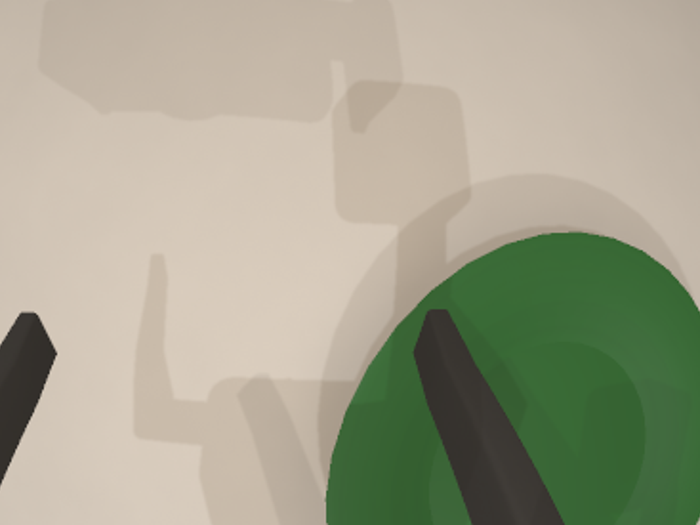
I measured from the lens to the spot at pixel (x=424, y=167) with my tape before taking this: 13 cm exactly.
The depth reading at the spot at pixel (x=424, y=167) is 13 cm.
